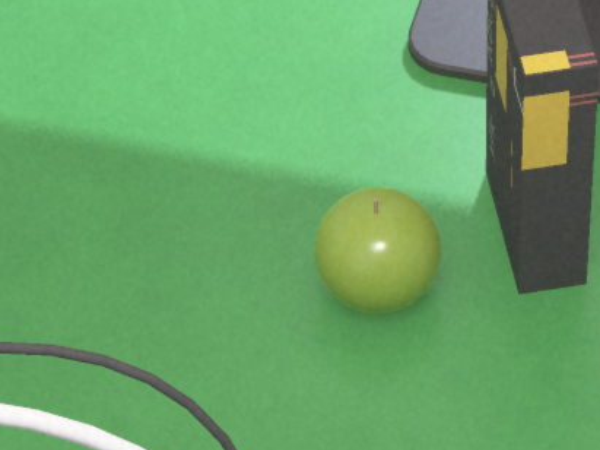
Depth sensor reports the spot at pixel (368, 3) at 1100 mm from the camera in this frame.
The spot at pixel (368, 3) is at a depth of 1100 mm.
